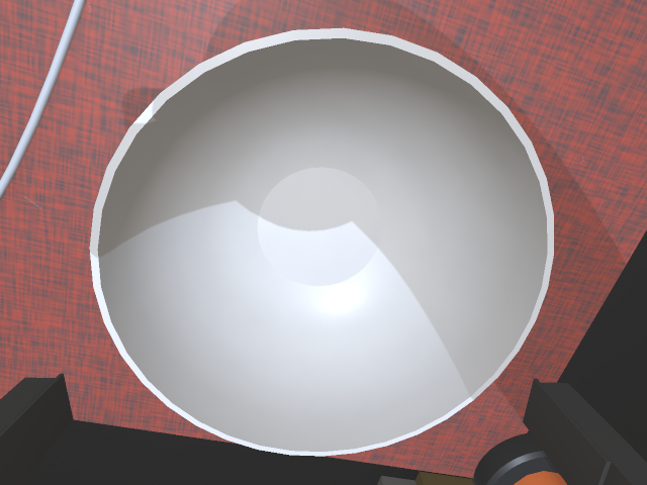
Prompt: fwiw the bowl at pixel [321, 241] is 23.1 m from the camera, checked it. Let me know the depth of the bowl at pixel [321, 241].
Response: It looks closer to 23.1 cm, so I'd double-check that 23.1 m.

